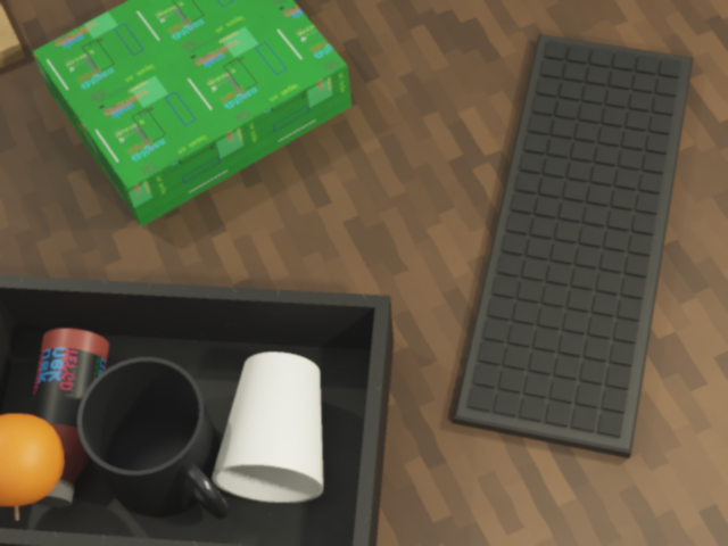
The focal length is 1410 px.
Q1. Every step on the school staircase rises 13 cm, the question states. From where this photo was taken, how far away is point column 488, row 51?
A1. Roughly 119.8 cm from the viewpoint.

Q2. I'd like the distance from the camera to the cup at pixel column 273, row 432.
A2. I'd say 95.9 cm.

